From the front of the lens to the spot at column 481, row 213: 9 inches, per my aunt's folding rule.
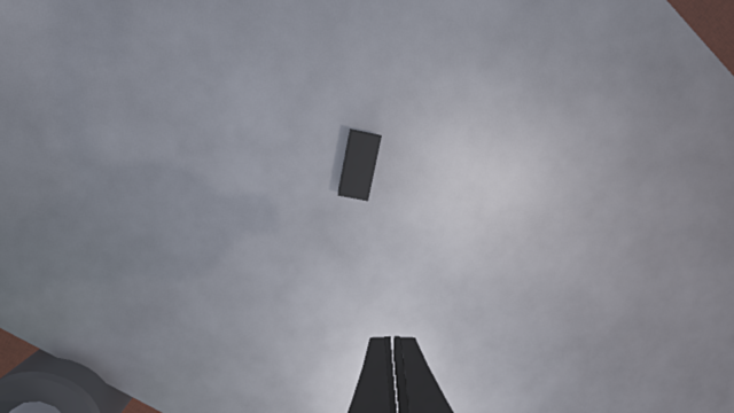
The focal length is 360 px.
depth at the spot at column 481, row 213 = 9 inches
